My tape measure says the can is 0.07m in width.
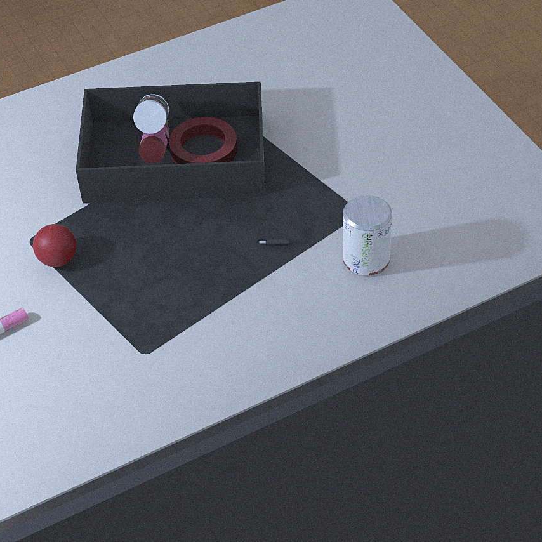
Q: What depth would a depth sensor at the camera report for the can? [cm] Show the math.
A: Actual size: about 7.0 cm (from the question)
Opposite edges: (343, 235), (390, 235)
Size in pixels = 390 - 343 = 47 px
Focal length: about 1270 px
Distance = focal length * actual size / size in pixels = 1270 * 7.0 / 47 = 189.1 cm
